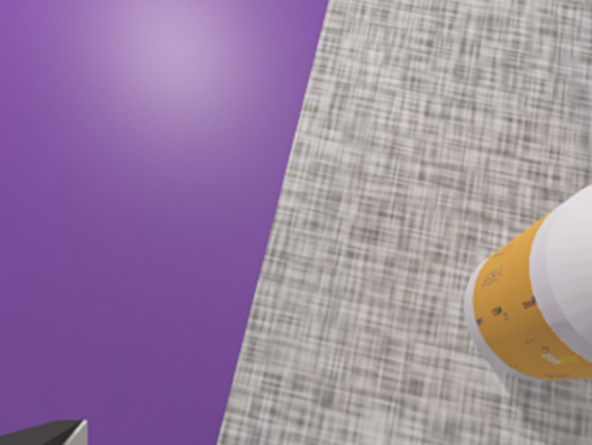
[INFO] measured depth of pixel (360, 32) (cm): 31
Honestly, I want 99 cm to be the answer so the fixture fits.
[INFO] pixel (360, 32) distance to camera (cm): 31
